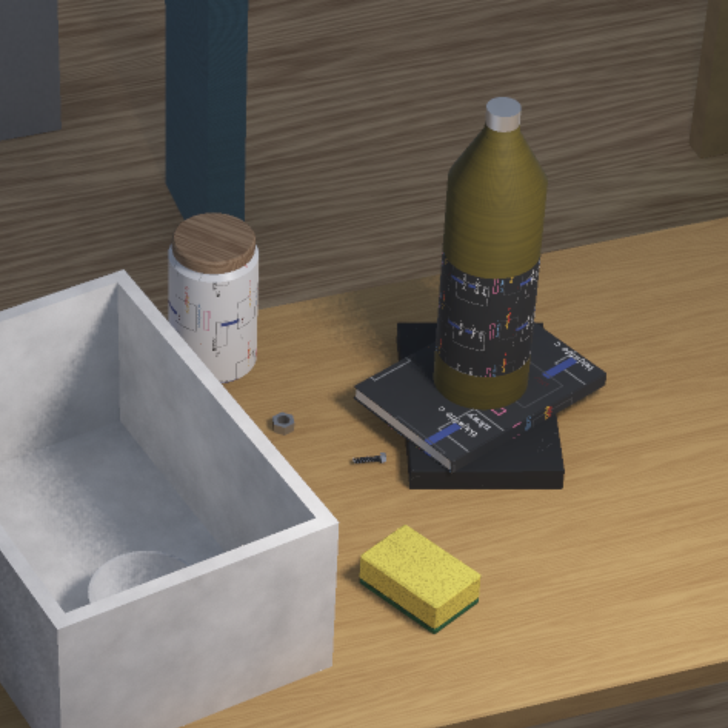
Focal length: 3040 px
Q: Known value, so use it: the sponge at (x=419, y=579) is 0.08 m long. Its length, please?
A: 0.08 m
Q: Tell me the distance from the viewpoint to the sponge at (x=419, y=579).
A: ~2.15 m
